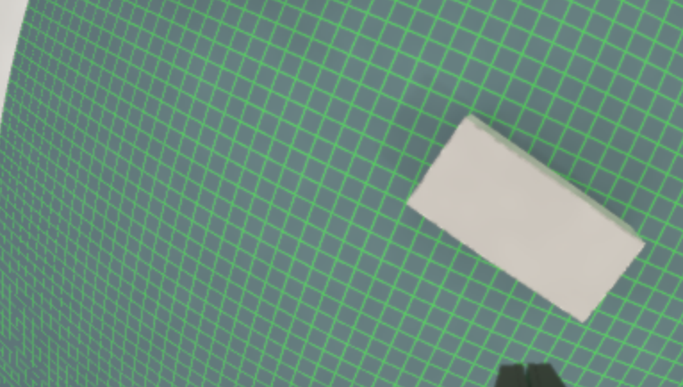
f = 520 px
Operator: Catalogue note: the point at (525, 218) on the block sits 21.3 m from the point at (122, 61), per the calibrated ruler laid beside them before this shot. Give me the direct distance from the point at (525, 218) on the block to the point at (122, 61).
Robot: That 21.3 m doesn't fit this picture. I'd estimate 21.3 cm.
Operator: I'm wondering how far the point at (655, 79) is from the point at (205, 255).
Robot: 22.2 cm
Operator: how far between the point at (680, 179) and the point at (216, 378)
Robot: 25.1 cm
